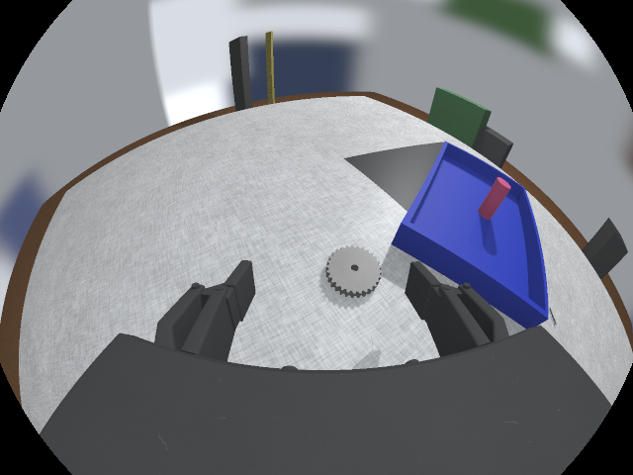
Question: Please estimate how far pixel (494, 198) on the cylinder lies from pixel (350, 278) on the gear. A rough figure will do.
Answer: ~24 centimetres.

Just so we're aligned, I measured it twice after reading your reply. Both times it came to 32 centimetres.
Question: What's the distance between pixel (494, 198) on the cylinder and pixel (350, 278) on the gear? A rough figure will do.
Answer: 32 centimetres.

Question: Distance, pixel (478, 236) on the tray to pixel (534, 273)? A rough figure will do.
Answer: ~13 centimetres.

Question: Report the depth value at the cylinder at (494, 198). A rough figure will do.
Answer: ~29 centimetres.

